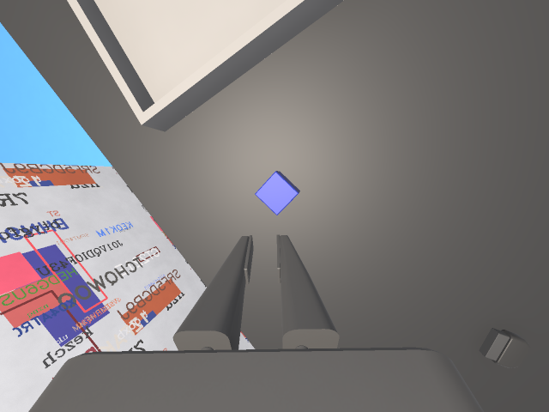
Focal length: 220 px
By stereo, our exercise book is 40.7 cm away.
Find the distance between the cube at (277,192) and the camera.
18.2 cm from the camera.
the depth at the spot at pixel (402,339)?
Maybe 21.1 cm.
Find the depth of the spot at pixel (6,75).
I'd say 131.7 cm.
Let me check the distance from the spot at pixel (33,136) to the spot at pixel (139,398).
roughly 200.6 cm
